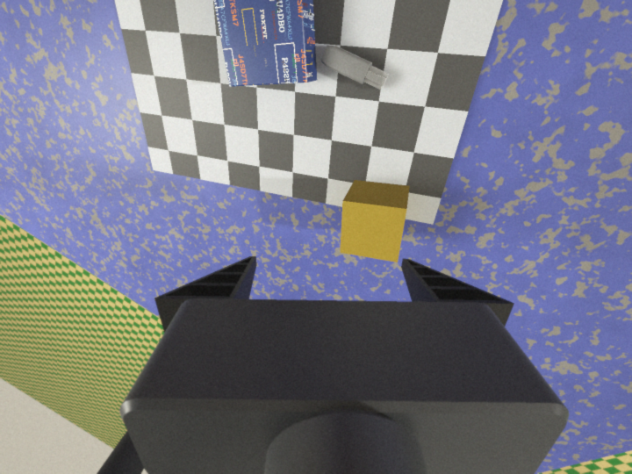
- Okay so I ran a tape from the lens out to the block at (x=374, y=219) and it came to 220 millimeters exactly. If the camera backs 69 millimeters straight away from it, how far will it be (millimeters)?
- 289 millimeters
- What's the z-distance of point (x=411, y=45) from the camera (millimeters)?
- 200 millimeters
